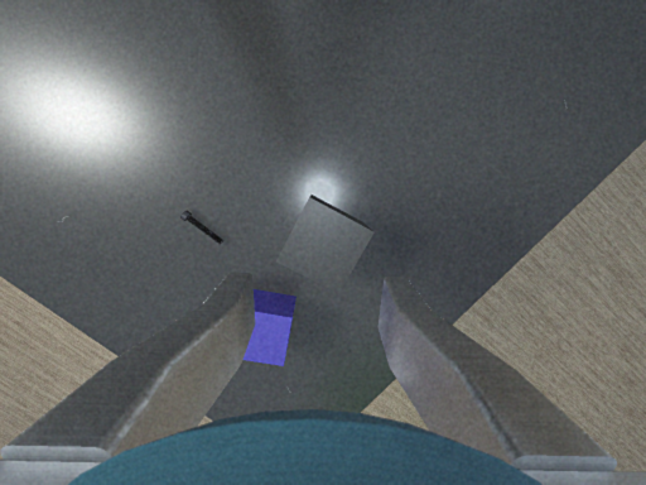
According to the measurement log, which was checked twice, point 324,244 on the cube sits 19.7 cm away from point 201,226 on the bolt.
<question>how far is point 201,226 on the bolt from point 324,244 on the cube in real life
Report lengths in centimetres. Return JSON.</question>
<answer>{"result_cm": 19.7}</answer>
